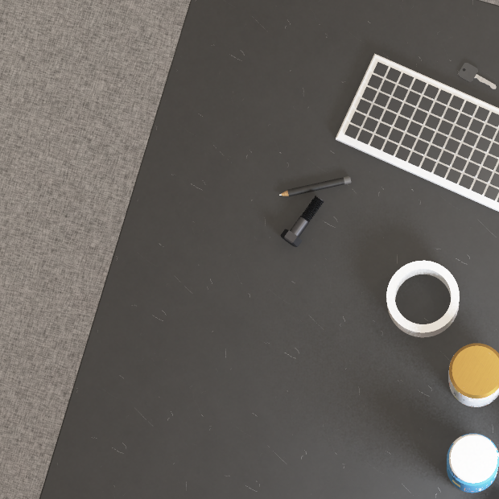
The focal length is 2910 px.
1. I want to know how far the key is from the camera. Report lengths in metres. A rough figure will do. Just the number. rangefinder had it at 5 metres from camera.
5
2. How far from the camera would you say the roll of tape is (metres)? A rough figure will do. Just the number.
4.9
